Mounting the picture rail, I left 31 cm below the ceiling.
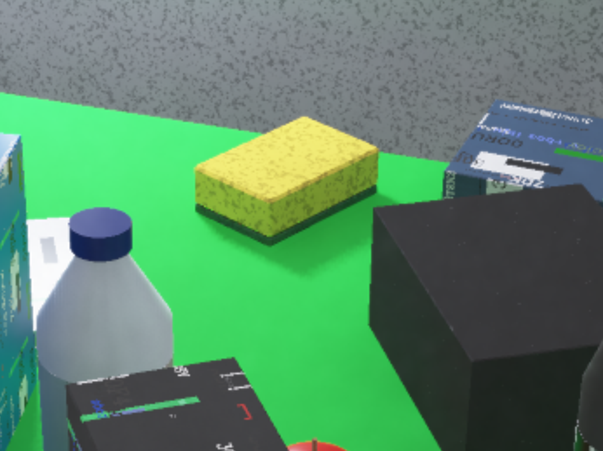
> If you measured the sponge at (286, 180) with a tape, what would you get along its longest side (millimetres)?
118 mm
